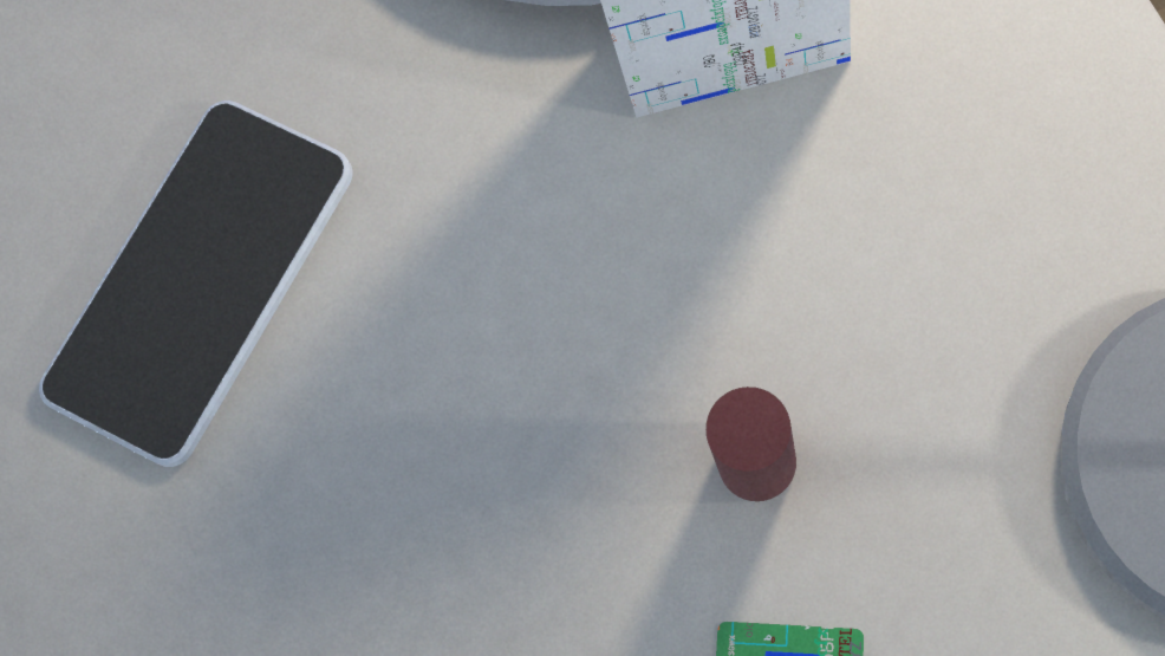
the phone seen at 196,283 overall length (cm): 14
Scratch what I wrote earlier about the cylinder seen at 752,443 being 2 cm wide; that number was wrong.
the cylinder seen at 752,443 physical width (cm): 3
